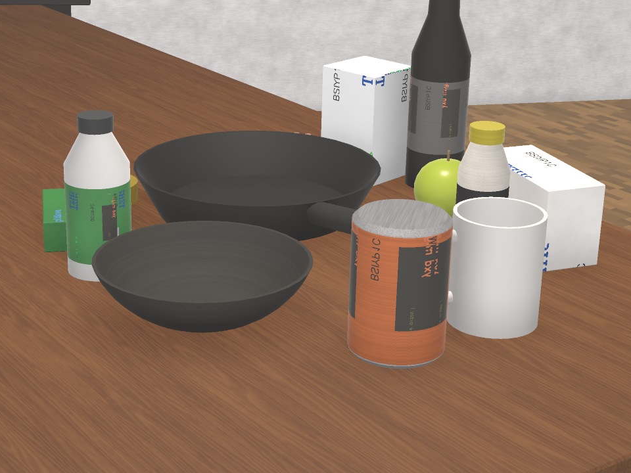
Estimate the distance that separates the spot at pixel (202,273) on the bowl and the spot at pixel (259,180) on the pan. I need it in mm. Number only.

272

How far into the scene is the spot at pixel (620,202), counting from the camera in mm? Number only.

3498

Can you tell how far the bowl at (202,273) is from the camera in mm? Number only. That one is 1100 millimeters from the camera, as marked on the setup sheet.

1100

